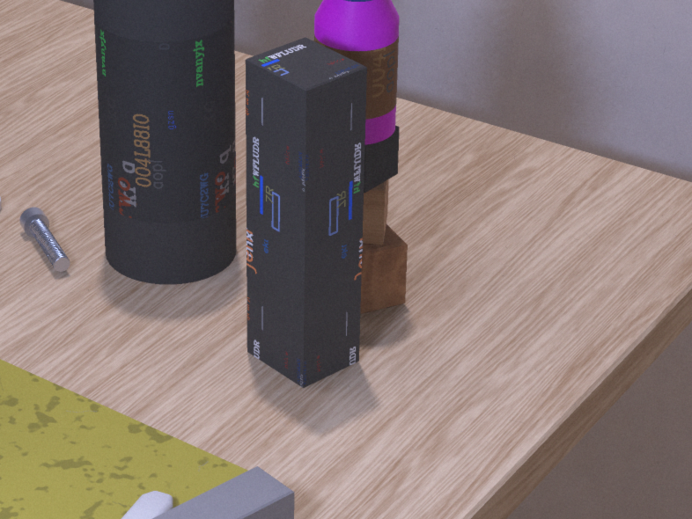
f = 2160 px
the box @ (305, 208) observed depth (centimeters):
107.2
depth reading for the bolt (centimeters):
124.2
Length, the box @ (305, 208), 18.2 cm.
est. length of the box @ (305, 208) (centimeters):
18.2
